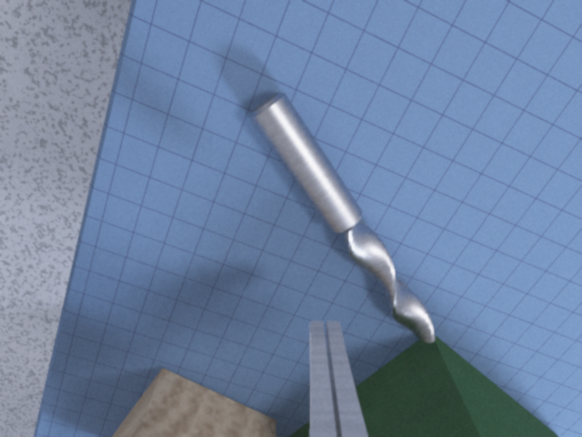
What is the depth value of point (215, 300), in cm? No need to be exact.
about 15 centimeters

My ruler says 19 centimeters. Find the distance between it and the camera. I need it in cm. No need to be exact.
19 centimeters

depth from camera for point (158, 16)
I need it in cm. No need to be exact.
about 14 centimeters

